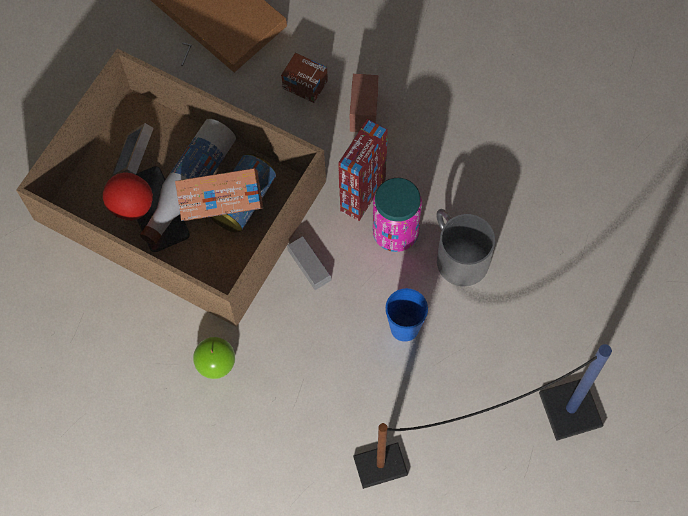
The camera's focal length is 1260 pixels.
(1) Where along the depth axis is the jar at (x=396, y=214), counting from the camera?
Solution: Around 199 cm
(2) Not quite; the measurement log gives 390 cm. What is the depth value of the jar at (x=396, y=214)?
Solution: 390 cm
